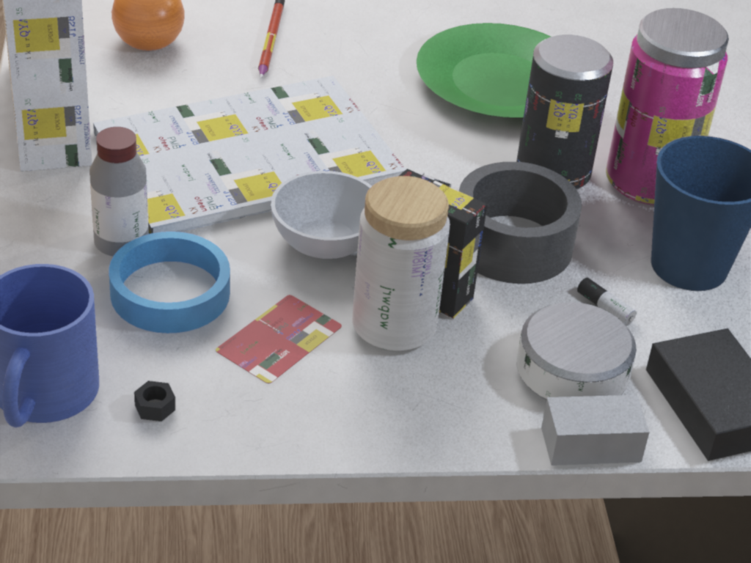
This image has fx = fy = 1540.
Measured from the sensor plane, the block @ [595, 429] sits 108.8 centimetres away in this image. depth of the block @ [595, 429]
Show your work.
Distance ≈ 108.8 cm (as stated)
Answer: 108.8 cm
